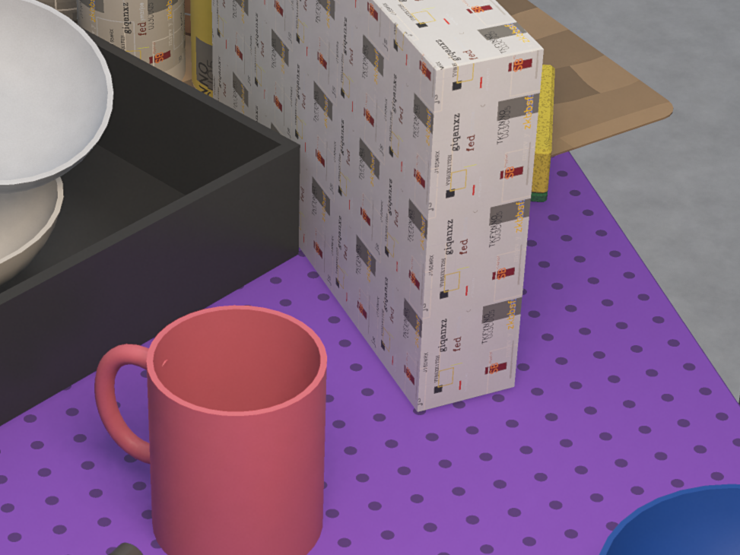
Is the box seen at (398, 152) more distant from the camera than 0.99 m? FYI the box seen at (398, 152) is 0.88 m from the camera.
No

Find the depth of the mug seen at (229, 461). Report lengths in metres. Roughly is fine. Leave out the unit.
0.81

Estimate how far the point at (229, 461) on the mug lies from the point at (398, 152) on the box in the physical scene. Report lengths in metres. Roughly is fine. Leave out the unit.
0.15

